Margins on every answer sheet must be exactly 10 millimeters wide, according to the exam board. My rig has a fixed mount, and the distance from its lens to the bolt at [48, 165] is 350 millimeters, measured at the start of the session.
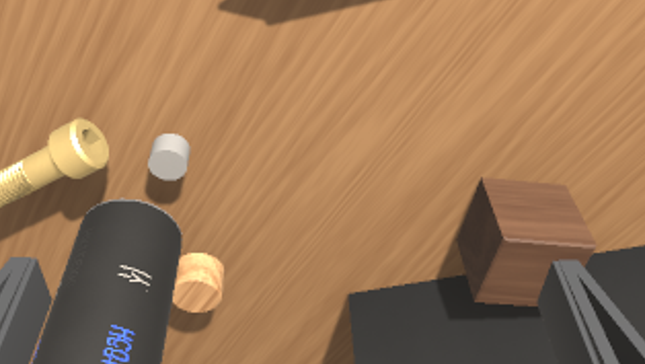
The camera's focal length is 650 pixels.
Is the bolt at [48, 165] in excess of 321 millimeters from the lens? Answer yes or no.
Yes.
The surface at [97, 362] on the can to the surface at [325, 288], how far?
189 millimeters.
